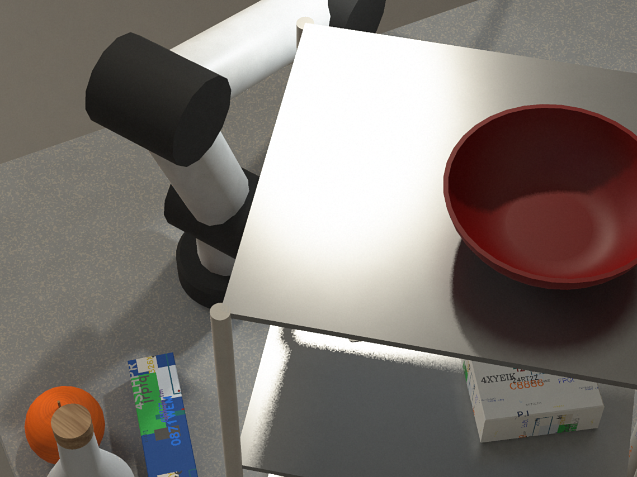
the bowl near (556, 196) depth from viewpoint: 90.9 cm
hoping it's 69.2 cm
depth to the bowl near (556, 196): 90.9 cm
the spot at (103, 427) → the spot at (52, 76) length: 142.3 cm
